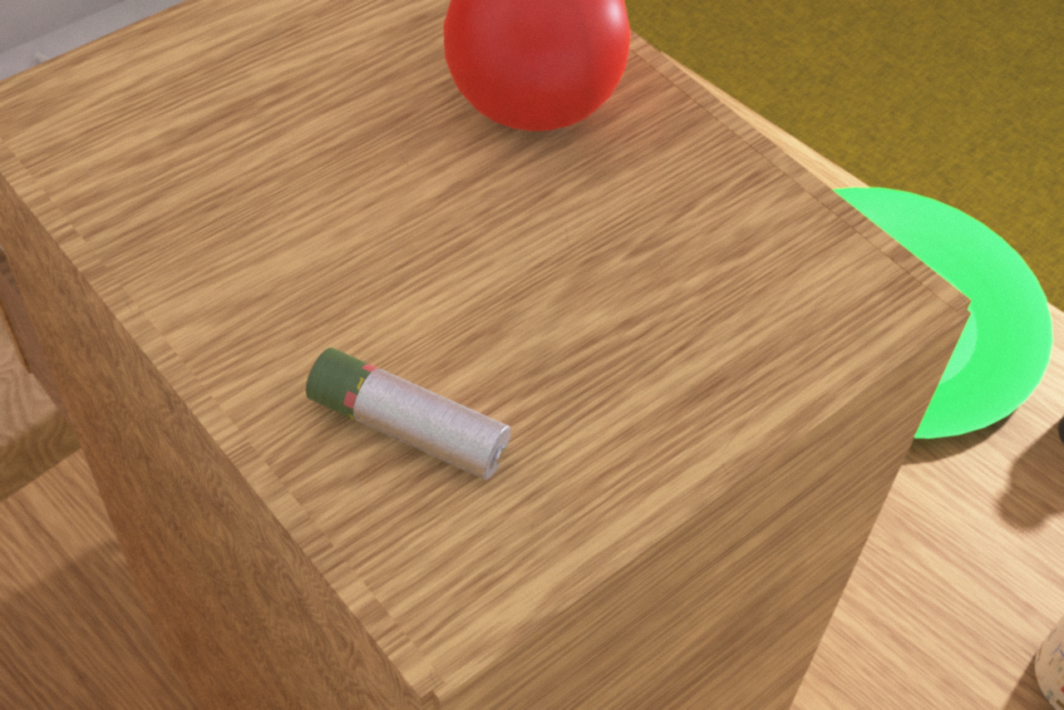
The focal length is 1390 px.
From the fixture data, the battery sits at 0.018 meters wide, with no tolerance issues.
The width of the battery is 0.018 meters.
